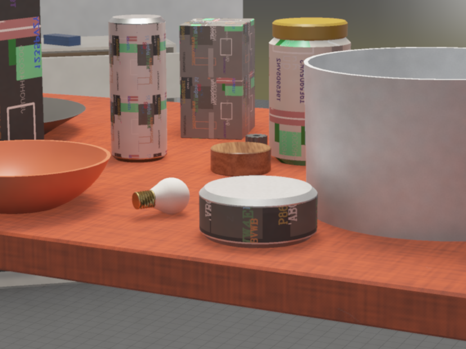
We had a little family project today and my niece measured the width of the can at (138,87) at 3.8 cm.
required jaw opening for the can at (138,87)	3.8 cm
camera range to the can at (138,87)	84.4 cm
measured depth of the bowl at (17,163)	78.4 cm
